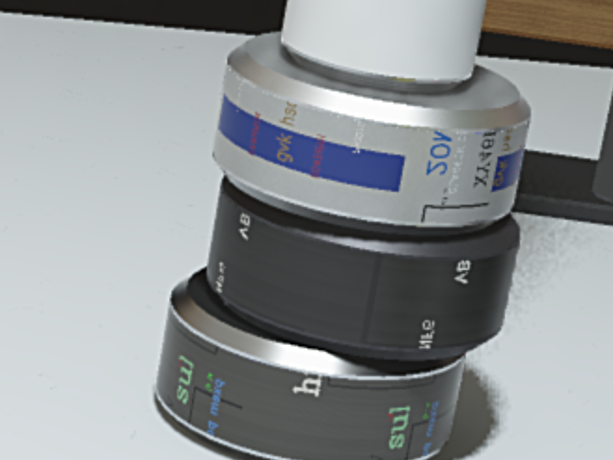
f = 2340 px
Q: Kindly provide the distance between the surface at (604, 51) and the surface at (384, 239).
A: 3384 mm.
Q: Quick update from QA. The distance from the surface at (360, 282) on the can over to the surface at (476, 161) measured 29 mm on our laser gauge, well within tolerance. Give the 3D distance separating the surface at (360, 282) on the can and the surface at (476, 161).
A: 29 mm.
